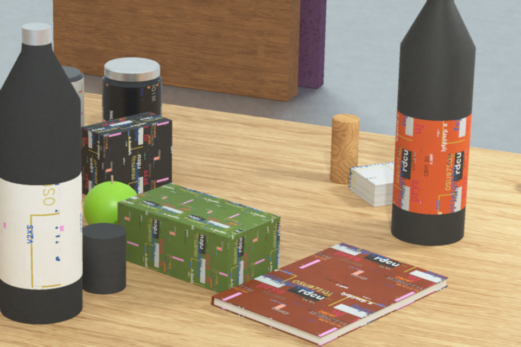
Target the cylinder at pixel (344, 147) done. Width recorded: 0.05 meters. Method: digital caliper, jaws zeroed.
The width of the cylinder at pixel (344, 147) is 0.05 meters.
